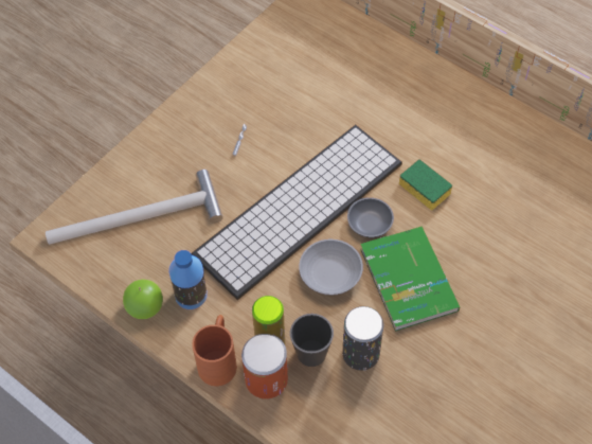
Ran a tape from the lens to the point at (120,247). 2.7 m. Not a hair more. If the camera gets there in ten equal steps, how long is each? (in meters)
0.27
